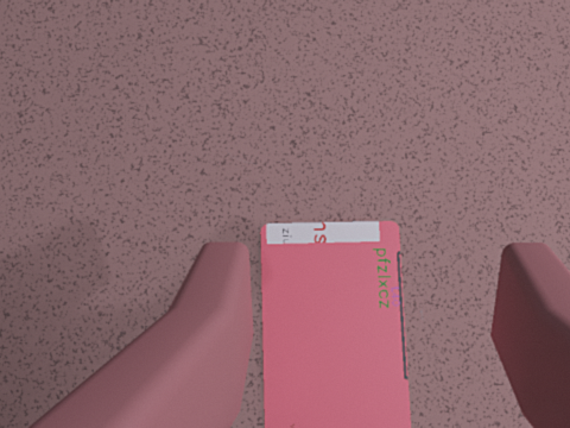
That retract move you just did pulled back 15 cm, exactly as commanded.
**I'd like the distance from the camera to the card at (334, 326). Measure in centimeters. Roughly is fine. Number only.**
24

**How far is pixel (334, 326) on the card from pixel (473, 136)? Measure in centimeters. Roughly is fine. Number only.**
10

